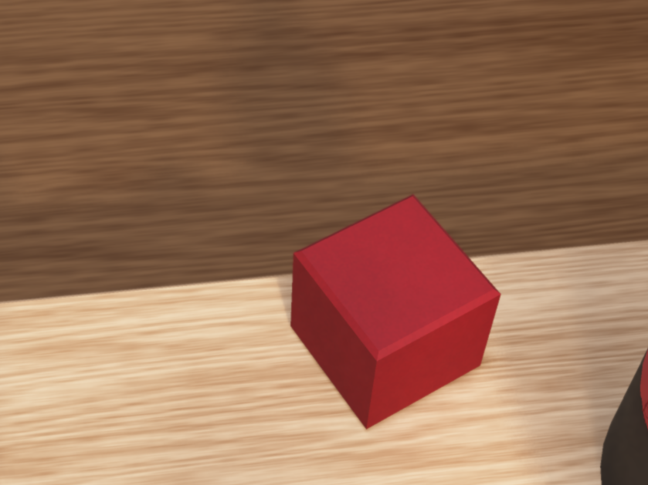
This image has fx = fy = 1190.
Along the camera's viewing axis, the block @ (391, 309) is 29 cm out.
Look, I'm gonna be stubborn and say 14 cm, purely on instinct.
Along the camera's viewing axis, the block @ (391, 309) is 29 cm out.
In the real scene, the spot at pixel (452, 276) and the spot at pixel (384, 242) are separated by 2 cm, point to point.
